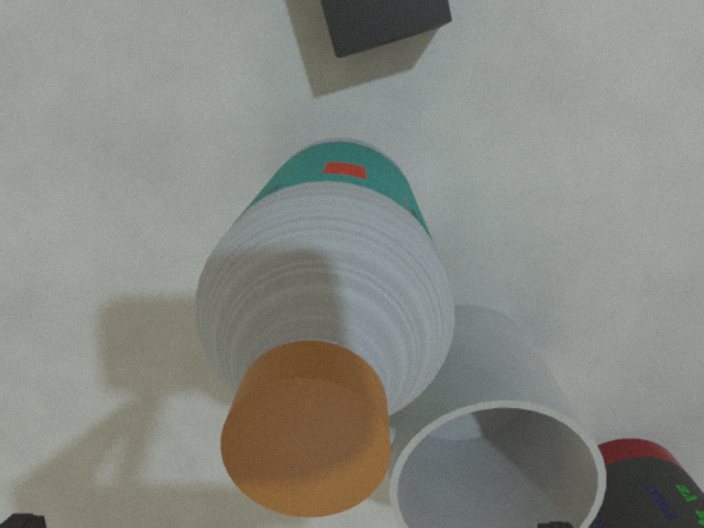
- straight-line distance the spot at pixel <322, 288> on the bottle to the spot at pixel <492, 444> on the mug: 21 centimetres.
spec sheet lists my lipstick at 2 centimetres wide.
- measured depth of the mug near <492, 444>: 28 centimetres.
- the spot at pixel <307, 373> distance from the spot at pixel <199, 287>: 6 centimetres.
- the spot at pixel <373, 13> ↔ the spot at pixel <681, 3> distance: 13 centimetres.
